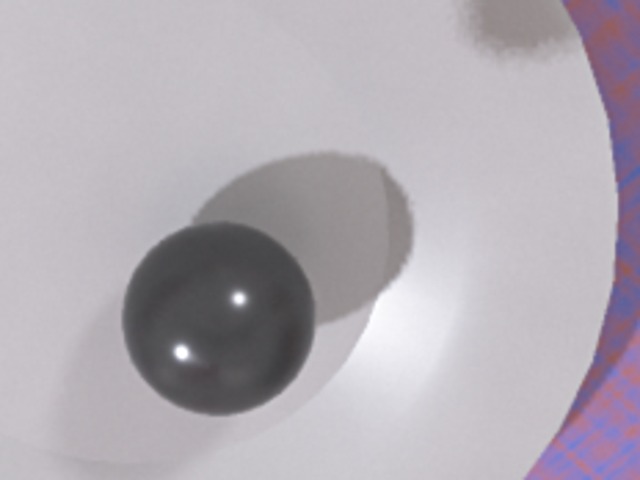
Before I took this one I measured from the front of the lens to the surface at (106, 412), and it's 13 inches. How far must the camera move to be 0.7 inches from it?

Going by the figure you gave, it's 12.3 inches.

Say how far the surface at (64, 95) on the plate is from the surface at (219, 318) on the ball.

As the crow flies, the surface at (64, 95) on the plate to the surface at (219, 318) on the ball is 2.8 inches.

